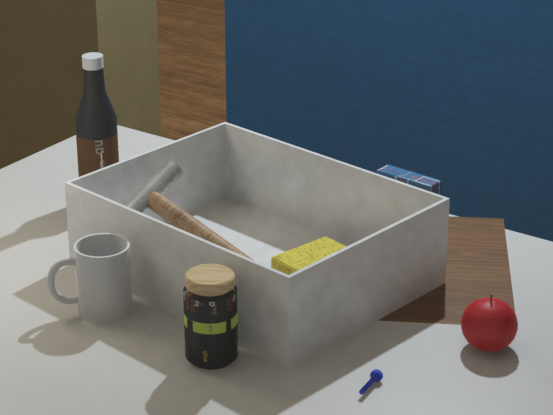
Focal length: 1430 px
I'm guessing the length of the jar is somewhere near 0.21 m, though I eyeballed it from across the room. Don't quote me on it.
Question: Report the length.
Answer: I make the jar about 0.12 m.

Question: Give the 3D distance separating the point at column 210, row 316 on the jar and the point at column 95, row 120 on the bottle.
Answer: About 0.49 m apart.

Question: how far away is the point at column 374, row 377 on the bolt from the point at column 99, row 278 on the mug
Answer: I get 0.36 m.

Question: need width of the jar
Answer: That'd be about 0.06 m.

